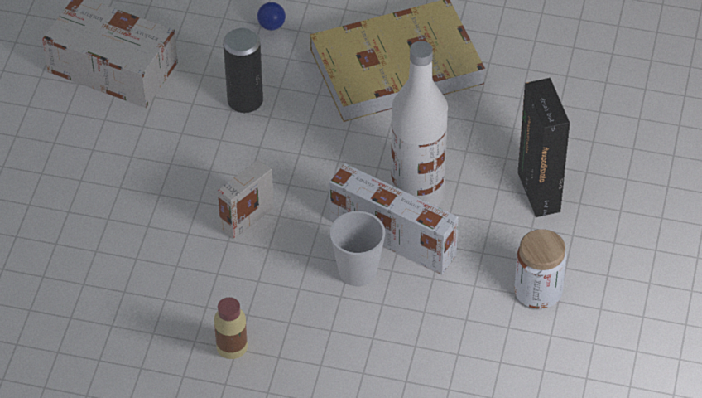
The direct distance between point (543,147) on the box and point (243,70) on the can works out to 0.46 m.
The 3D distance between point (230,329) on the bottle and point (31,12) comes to 0.72 m.
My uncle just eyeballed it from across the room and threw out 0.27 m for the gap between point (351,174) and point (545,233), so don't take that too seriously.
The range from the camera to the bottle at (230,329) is 3.05 m.
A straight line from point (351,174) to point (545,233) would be 0.29 m long.
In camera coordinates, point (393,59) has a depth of 3.4 m.
